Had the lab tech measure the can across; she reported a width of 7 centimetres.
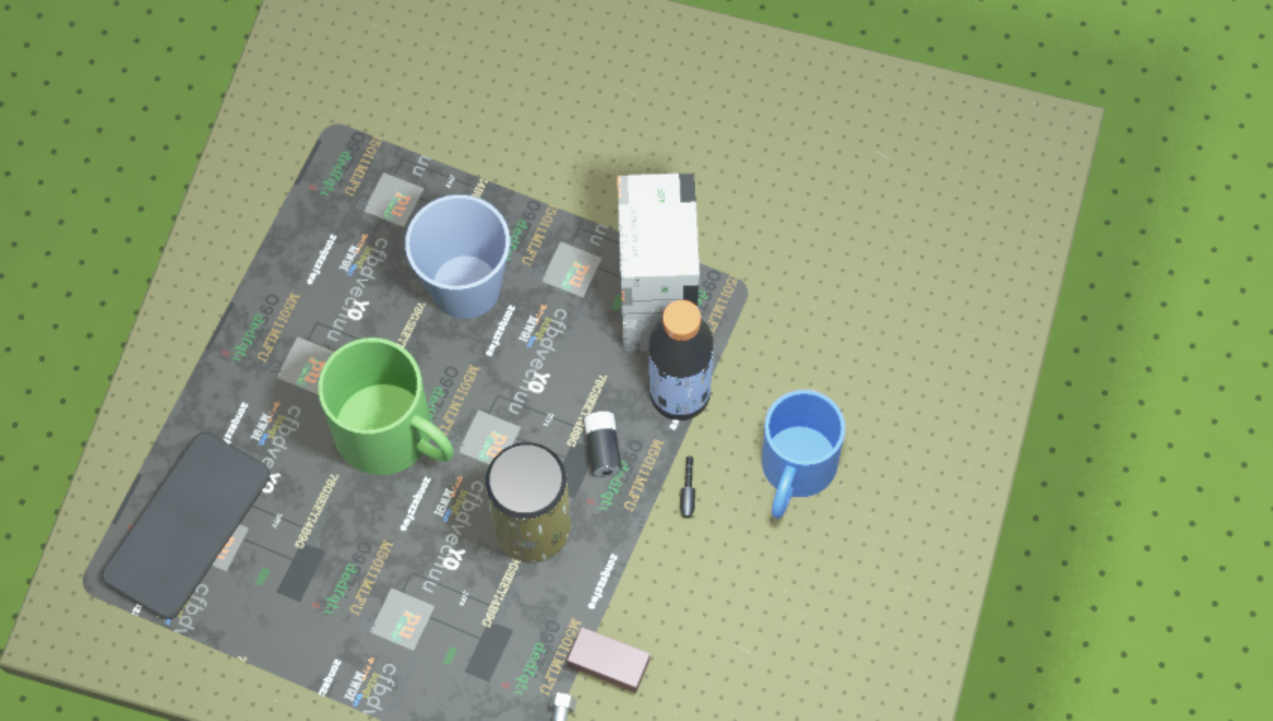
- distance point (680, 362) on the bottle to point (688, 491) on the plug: 15 centimetres.
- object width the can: 7 centimetres.
